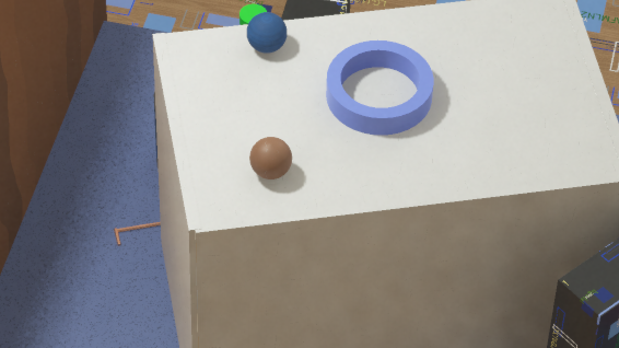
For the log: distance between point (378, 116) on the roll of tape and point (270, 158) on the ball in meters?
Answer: roughly 0.12 meters
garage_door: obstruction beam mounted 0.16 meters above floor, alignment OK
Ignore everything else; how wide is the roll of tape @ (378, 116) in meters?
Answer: roughly 0.1 meters
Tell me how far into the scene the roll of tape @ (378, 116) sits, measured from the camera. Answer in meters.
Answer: roughly 2.22 meters
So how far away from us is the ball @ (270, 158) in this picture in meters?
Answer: roughly 2.17 meters
